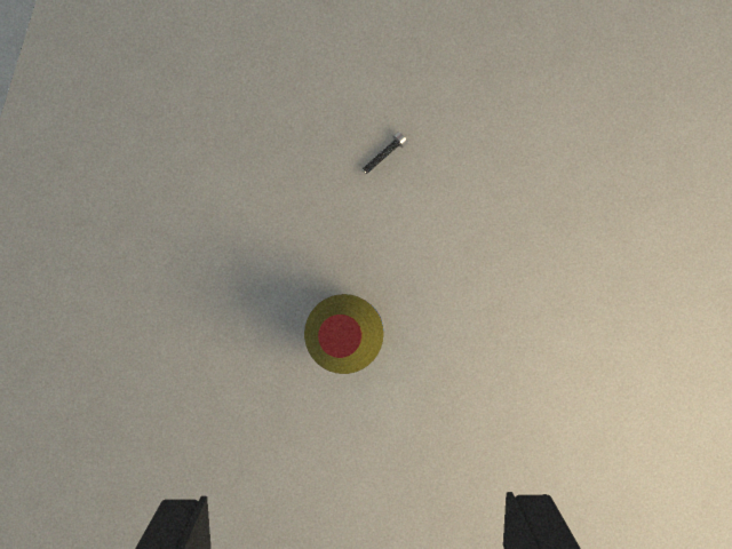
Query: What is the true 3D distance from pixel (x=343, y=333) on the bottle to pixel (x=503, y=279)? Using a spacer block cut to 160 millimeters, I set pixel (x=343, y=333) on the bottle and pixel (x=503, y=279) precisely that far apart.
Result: You said it's 160 millimeters.
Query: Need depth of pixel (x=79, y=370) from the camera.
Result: It's 409 millimeters away.
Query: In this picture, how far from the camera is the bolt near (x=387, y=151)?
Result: 405 millimeters.
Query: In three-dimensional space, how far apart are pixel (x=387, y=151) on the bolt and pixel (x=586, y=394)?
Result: It comes to 234 millimeters.
